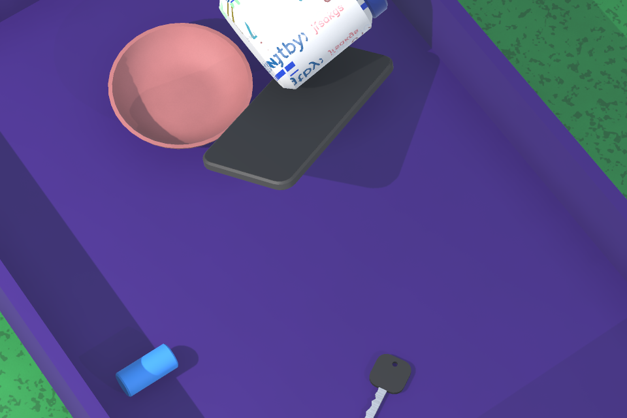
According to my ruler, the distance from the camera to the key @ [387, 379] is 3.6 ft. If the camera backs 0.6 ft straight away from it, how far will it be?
That would be 4.2 ft.

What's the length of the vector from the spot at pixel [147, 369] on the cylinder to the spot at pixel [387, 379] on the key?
I get 0.4 ft.

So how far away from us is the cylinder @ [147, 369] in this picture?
Depth: 3.6 ft.

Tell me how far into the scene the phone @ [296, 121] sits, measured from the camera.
3.7 ft.

